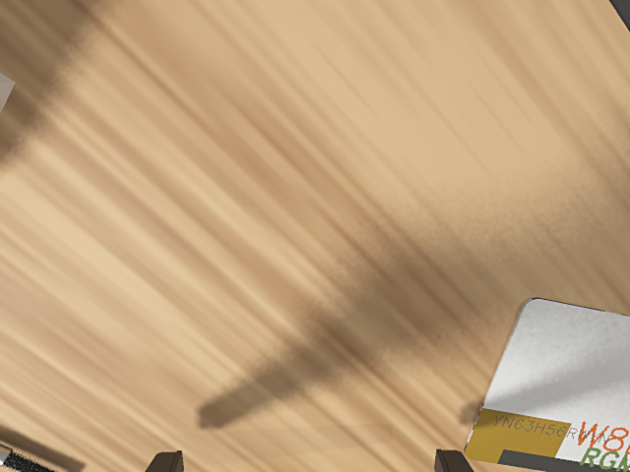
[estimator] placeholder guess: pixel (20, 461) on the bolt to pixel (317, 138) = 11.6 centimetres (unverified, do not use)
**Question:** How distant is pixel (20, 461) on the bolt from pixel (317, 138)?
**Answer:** 12 centimetres

